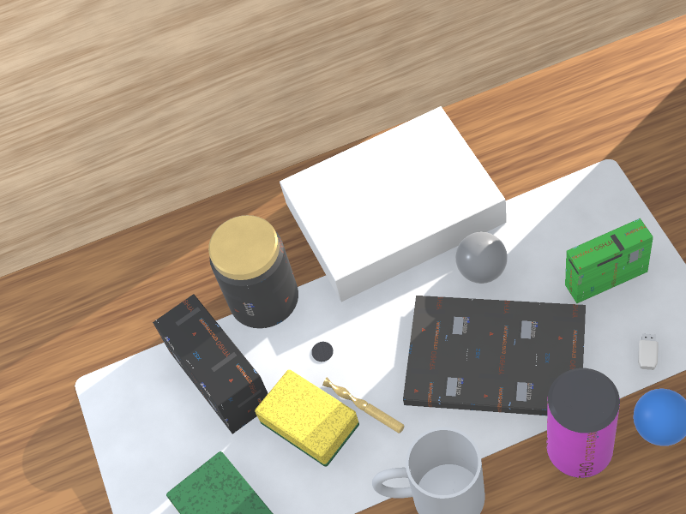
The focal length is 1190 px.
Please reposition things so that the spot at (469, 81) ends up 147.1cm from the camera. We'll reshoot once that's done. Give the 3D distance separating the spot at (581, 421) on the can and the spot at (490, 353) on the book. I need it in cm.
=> 18.6cm
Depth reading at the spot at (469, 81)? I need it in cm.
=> 168.9cm
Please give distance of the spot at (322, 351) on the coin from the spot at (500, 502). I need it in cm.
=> 25.5cm
